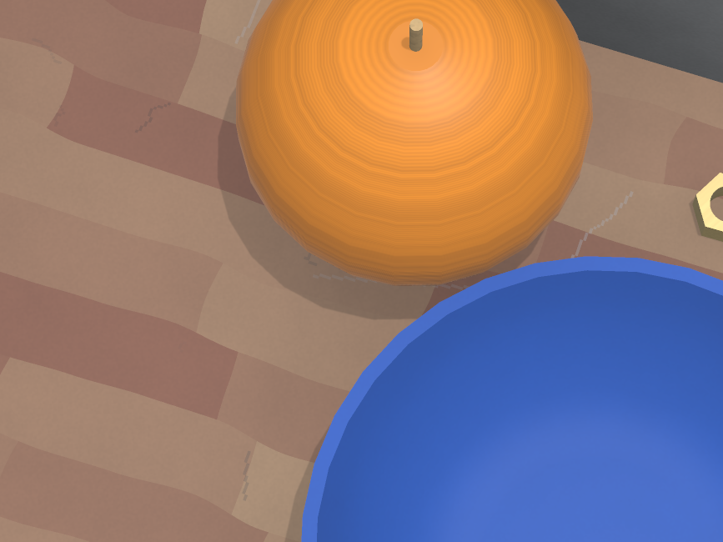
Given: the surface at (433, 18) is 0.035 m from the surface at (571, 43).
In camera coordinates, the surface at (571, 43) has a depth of 0.497 m.
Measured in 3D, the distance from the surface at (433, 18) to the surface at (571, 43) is 0.035 m.
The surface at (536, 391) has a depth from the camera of 0.521 m.
